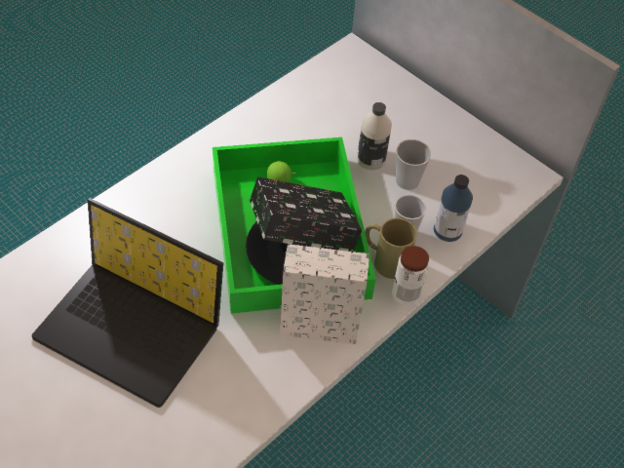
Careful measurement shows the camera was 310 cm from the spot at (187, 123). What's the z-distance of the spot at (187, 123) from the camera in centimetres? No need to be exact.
310 cm
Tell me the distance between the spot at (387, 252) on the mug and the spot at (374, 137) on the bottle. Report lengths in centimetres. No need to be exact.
30 cm
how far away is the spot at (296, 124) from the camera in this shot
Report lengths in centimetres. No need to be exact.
224 cm
